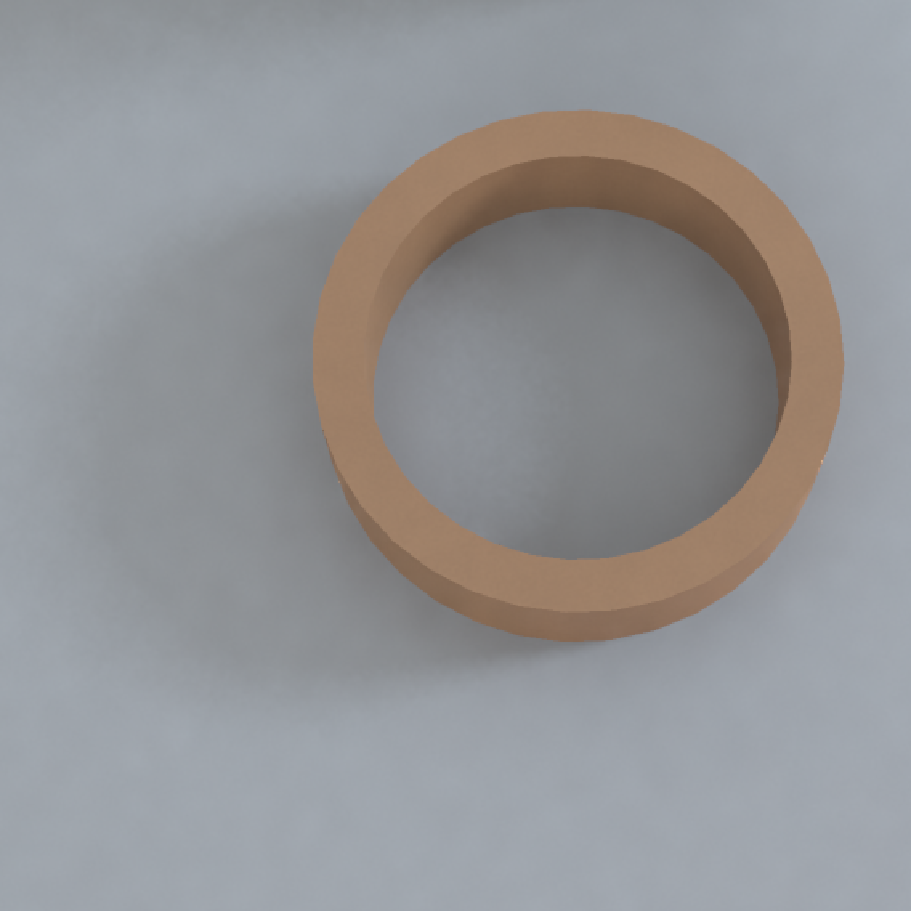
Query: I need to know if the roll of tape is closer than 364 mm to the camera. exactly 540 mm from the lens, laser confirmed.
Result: no
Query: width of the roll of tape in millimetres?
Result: 117
